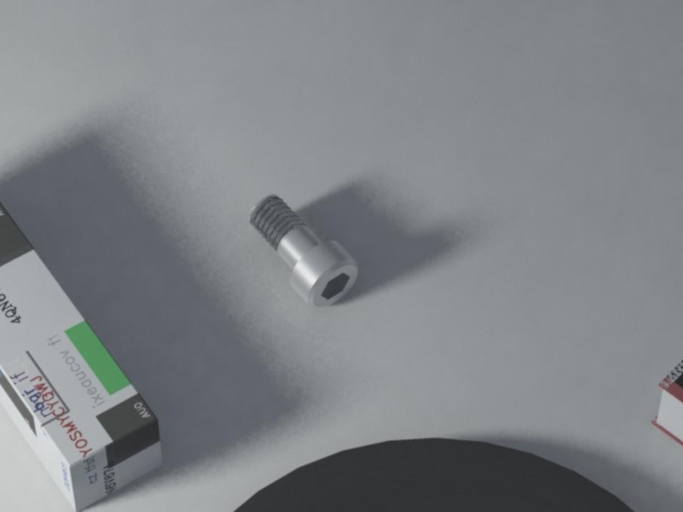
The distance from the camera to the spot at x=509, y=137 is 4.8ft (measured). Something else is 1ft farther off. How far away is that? 5.8ft
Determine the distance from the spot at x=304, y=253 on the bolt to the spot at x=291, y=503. 0.5ft
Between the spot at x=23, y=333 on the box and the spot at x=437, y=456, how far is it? 0.7ft
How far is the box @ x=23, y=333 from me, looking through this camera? 4.4ft
